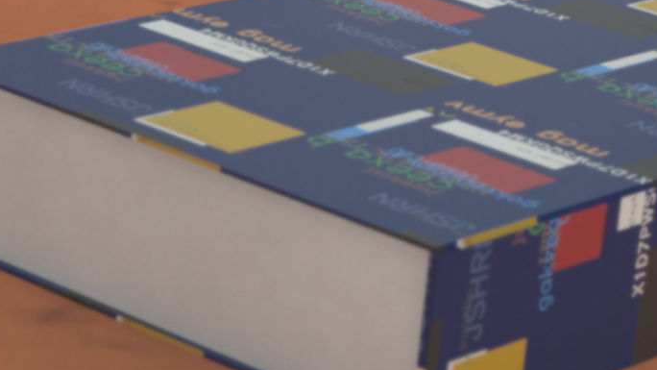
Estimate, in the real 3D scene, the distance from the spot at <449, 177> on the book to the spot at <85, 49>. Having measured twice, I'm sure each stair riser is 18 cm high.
~8.7 cm.
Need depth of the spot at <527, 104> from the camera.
~57.4 cm.
